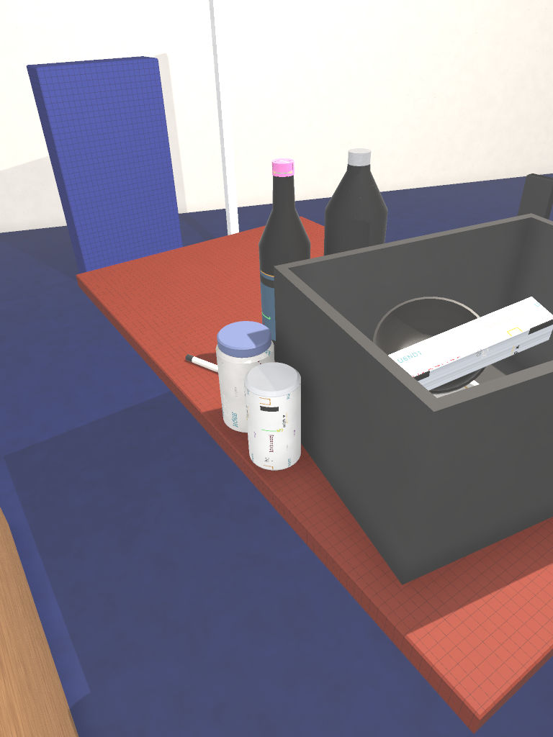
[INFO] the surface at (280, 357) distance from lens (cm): 68
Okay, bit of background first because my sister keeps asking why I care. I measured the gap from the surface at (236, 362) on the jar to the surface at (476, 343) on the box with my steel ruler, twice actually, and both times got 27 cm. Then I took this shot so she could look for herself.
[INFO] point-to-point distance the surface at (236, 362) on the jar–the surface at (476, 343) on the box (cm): 27
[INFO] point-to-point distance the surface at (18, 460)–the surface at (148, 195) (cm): 139
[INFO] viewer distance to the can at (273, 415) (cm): 59
